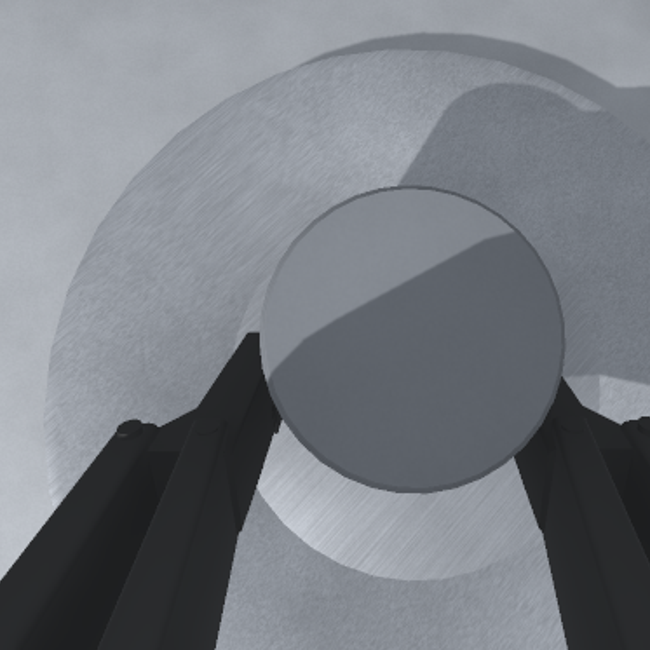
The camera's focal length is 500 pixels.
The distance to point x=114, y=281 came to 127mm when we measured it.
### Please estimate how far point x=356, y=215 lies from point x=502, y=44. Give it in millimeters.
110mm.

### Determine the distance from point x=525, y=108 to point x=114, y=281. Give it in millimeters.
114mm.

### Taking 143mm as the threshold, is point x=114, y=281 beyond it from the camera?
No.

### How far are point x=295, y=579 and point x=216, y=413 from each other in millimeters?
57mm.

